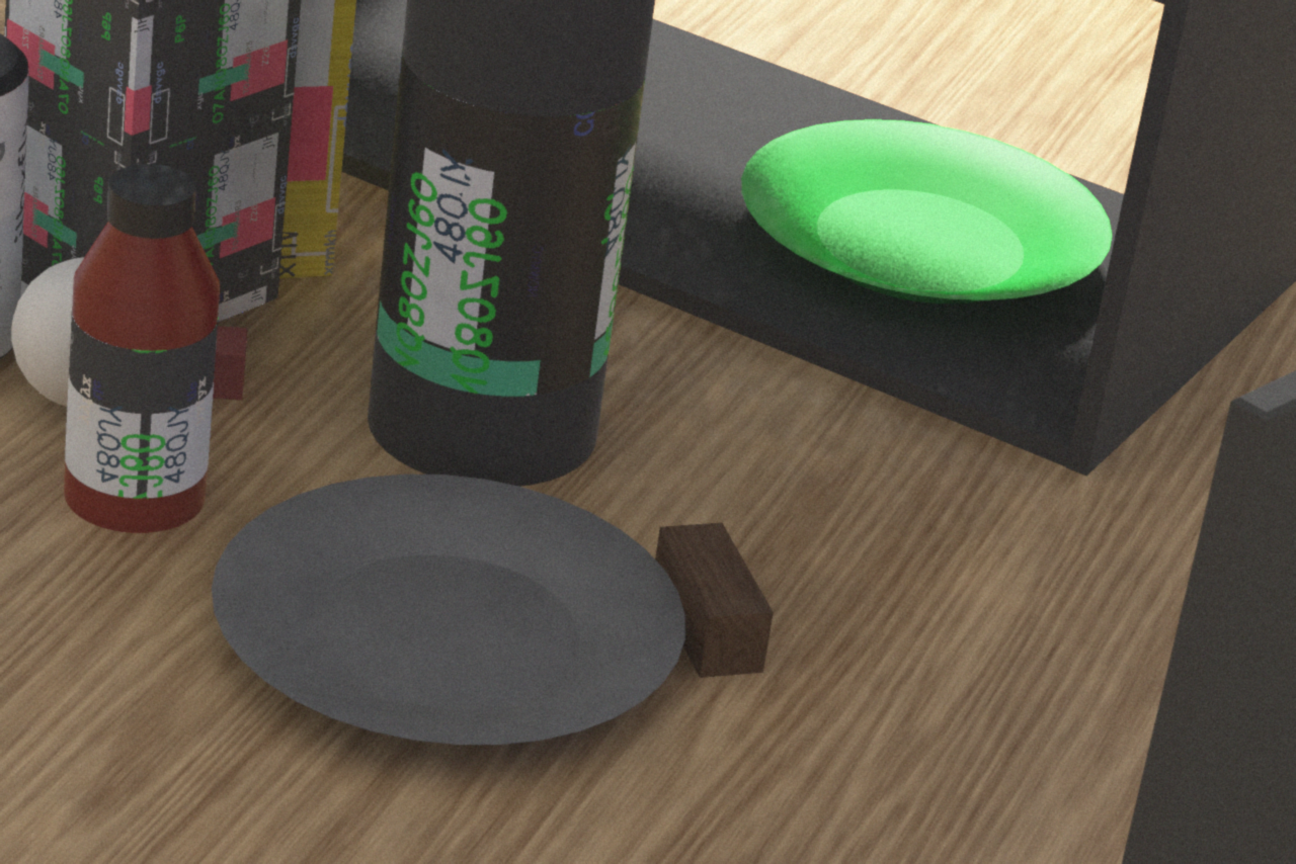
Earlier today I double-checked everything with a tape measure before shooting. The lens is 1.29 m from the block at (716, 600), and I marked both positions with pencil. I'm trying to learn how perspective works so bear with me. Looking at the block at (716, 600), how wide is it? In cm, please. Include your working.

Distance = 129.0 cm (from the question)
Edge pixels: (683, 608), (758, 585)
Size in the image = √((758 − 683)² + (608 − 585)²) = 78 px
Focal length ≈ 3690 px
Real size = distance × size in the image / focal length = 129.0 × 78 / 3690 = 2.7 cm
